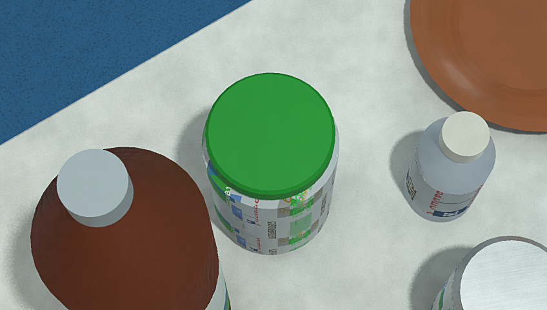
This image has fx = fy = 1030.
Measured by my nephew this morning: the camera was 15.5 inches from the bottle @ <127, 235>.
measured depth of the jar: 20.9 inches
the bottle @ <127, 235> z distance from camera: 15.5 inches
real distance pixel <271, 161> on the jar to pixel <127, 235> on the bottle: 5.9 inches
